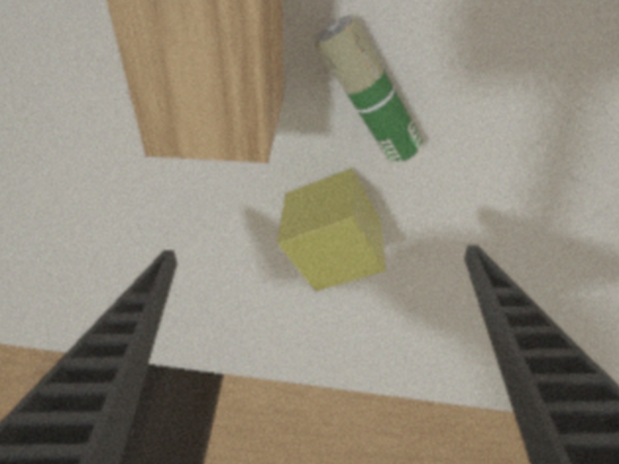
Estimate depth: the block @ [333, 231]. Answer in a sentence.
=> The block @ [333, 231] sits about 15.3 centimetres away.
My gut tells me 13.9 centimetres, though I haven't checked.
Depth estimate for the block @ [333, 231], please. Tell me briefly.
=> Looks like 15.3 centimetres.
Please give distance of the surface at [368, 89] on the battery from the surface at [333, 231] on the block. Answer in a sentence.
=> They're about 4.9 centimetres apart.
